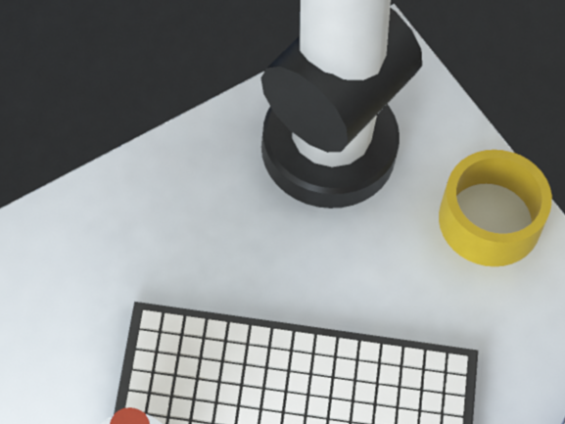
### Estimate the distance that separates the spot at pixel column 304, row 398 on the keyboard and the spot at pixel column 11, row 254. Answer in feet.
1

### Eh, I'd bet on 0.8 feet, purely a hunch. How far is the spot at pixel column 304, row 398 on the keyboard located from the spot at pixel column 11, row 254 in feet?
1

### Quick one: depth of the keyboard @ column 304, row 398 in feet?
4.7

